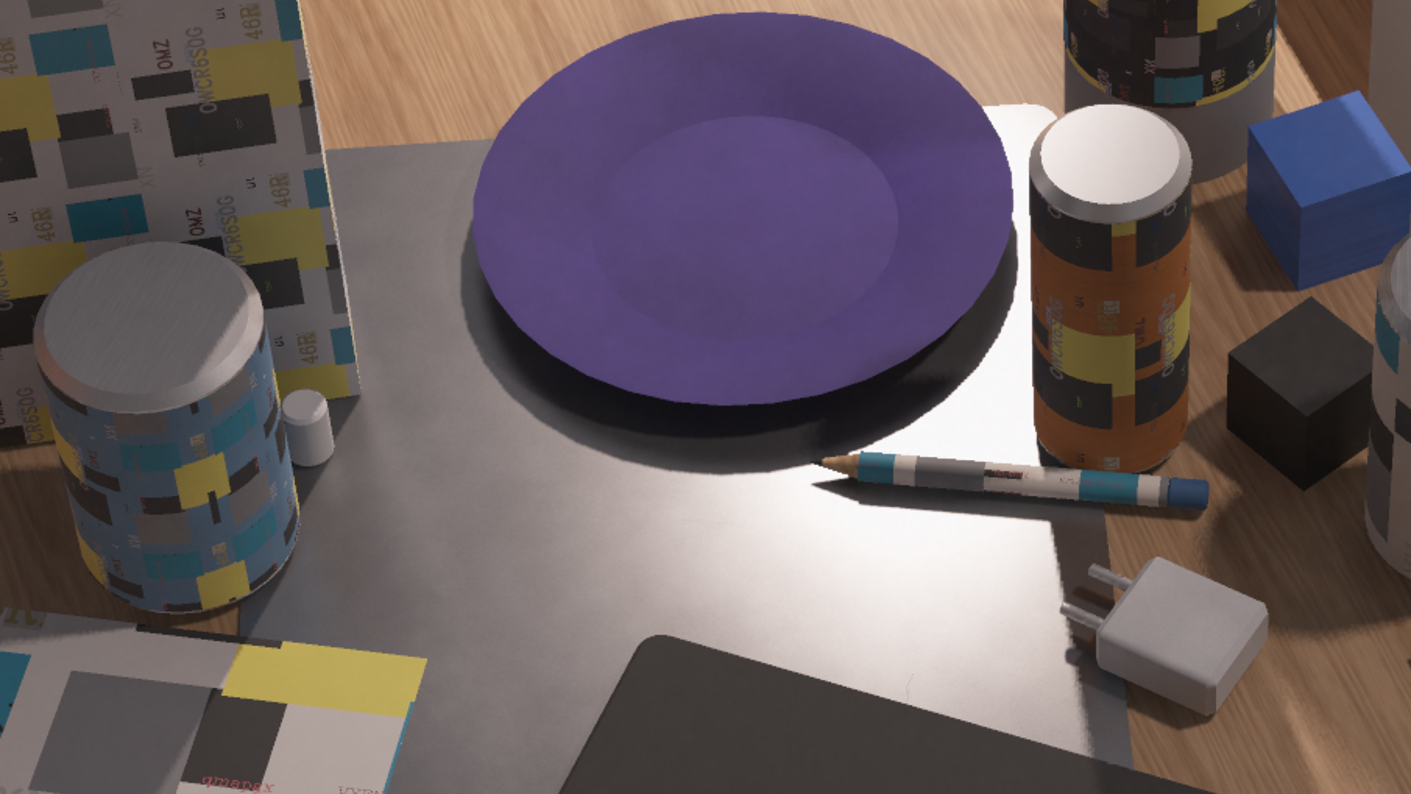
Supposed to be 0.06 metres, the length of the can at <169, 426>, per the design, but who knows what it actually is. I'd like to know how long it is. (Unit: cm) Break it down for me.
Distance from the camera ≈ 169.0 cm
Opposite edges: (131, 245), (205, 610)
Apparent span = sqrt((205 - 131)^2 + (610 - 245)^2) = 372 px
Focal length ≈ 5140 px
Actual span = distance from the camera * apparent span / focal length = 169.0 * 372 / 5140 = 12.2 cm
